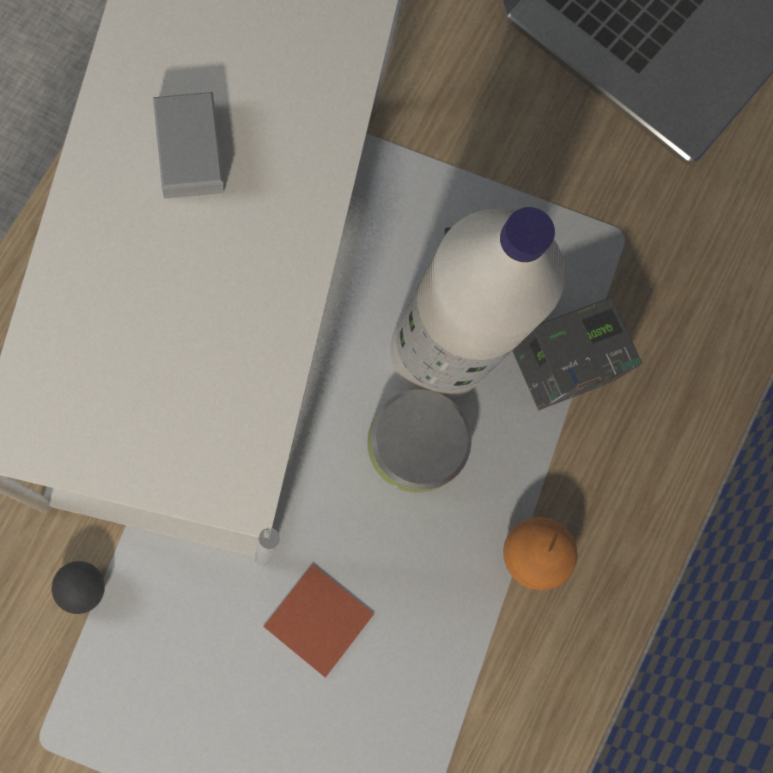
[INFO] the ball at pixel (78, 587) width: 4.1 cm
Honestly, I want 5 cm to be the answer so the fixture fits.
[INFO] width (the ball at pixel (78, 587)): 4.1 cm
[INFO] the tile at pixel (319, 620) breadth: 6.5 cm
